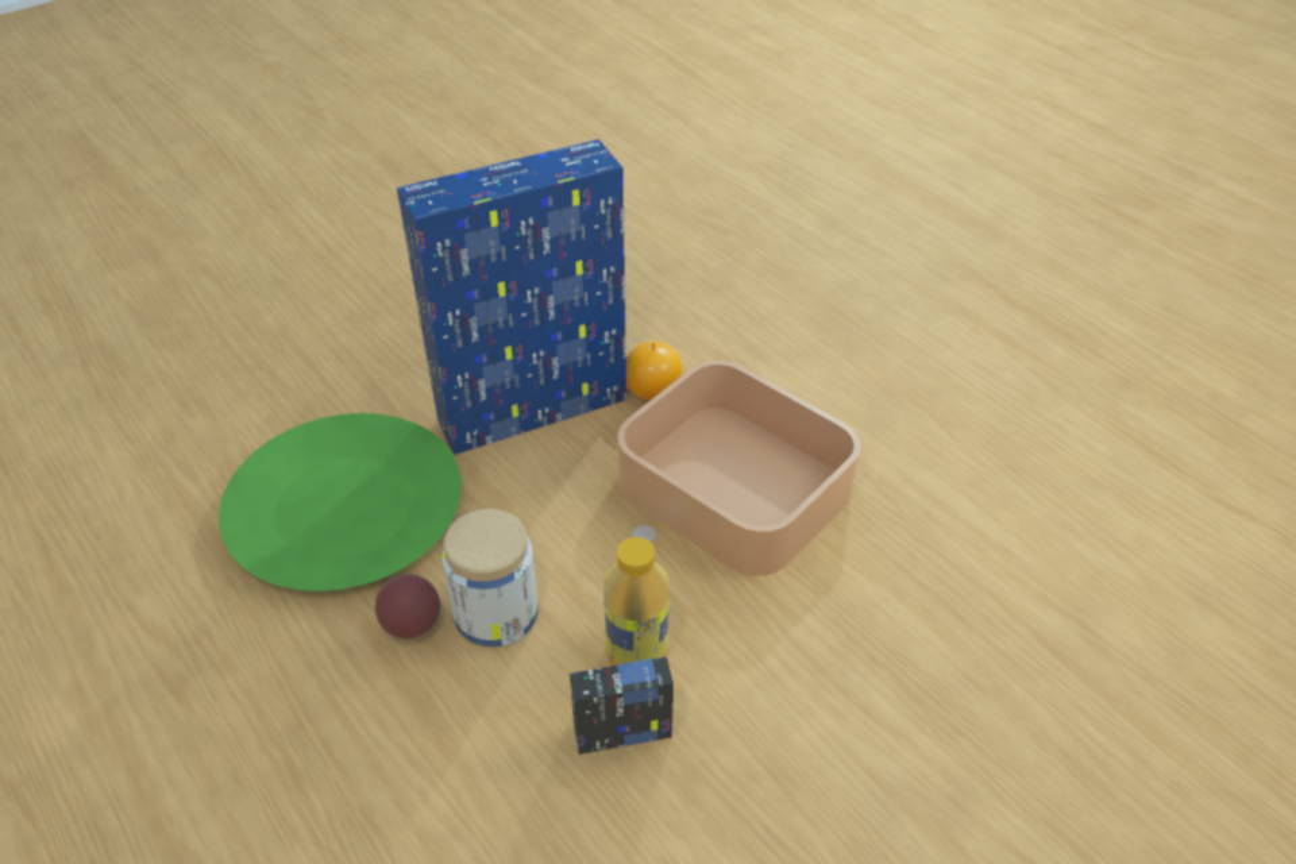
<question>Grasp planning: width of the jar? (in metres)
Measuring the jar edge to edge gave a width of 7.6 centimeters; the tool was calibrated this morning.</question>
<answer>0.076</answer>
